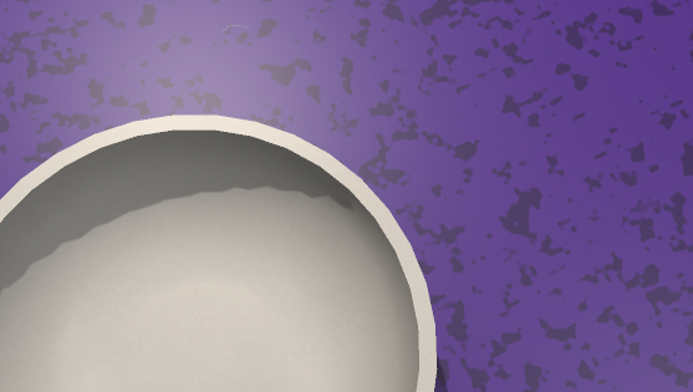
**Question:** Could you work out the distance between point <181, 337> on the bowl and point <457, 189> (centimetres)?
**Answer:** The distance is about 6.6 centimeters.

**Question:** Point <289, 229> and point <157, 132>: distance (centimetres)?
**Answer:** That's roughly 3.2 centimeters.

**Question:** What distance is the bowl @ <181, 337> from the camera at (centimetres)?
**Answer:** I'd estimate 16.1 centimeters.

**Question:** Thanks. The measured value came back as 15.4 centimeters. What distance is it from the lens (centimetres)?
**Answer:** The camera is 15.4 centimeters from the bowl @ <181, 337>.

